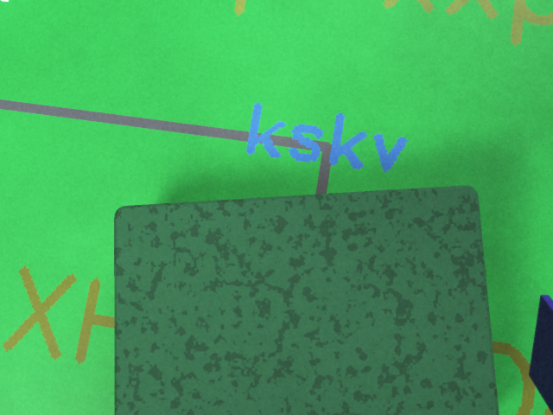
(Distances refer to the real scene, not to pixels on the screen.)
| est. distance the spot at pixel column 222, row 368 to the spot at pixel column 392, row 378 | 47 mm. |
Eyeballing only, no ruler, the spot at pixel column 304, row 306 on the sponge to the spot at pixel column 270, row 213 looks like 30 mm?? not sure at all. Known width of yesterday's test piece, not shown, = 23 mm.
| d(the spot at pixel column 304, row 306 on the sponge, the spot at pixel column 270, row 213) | 29 mm. |
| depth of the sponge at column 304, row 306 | 205 mm. |
